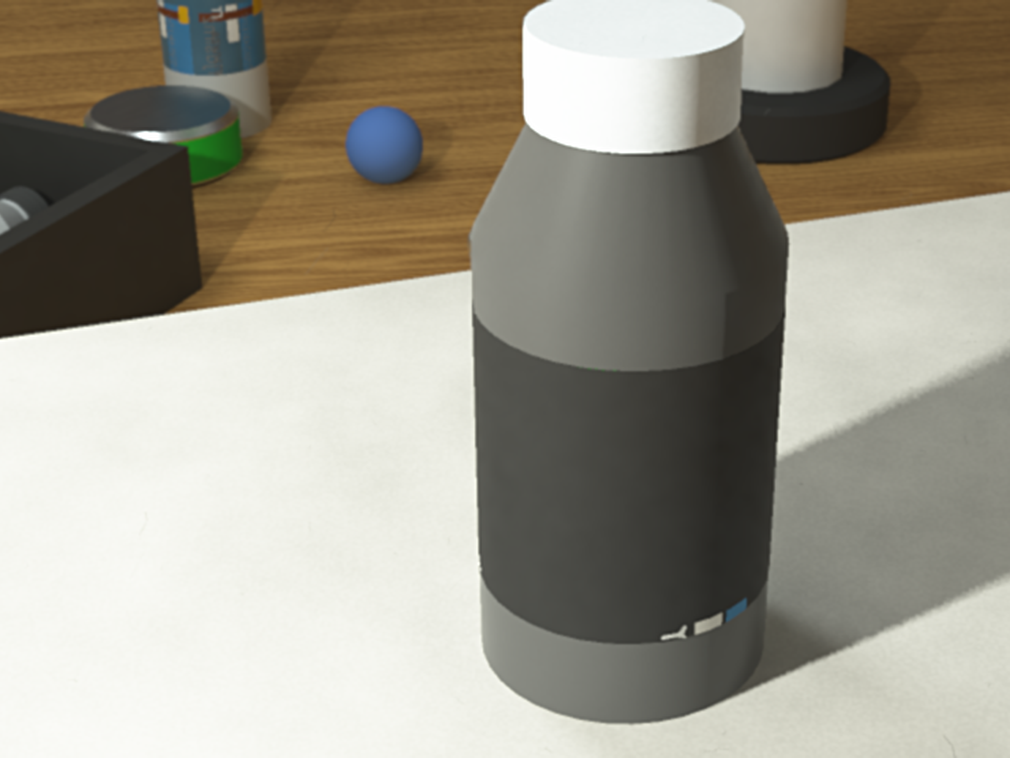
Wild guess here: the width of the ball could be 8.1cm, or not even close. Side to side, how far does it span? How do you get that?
Depth ≈ 102.2 cm
Endpoints: (346, 144), (422, 144)
Apparent size = 422 - 346 = 76 px
Focal length ≈ 1860 px
Physical size = depth * apparent size / focal length = 102.2 * 76 / 1860 = 4.2 cm
